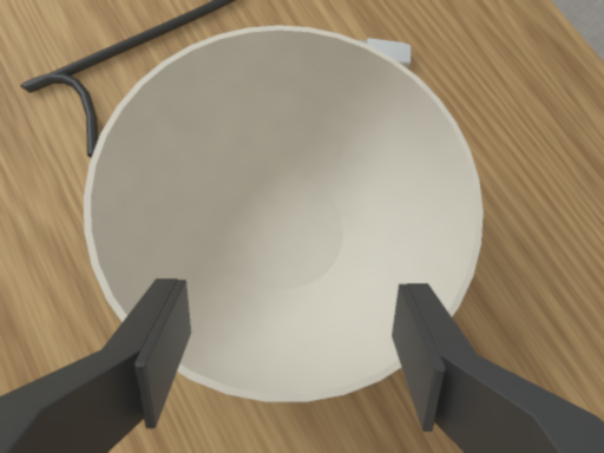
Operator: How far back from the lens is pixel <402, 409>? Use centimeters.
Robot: about 24 cm
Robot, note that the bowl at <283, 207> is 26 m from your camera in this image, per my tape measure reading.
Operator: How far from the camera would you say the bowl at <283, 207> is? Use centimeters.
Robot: About 26.5 cm, going by the photo. Is 26 m a typo?
